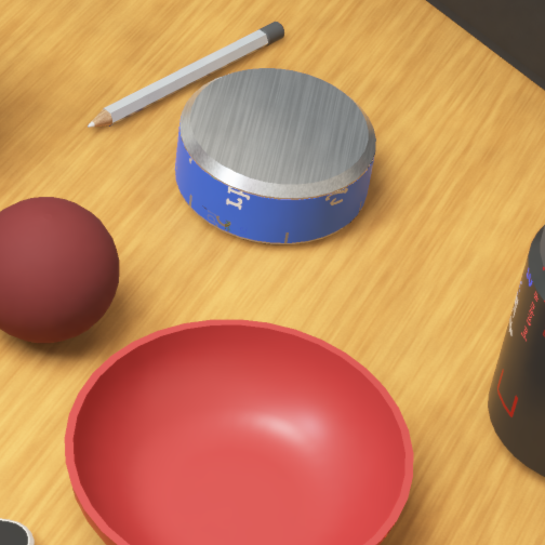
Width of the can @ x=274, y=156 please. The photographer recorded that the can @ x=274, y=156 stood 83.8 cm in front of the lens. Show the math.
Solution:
Distance from the camera = 83.8 cm, as given
Edges: (178, 142), (371, 170)
Span in the image = sqrt((371 - 178)**2 + (170 - 142)**2) = 195 px
Focal length ~ 1860 px
Physical span = distance from the camera * span in the image / focal length = 83.8 * 195 / 1860 = 8.8 cm
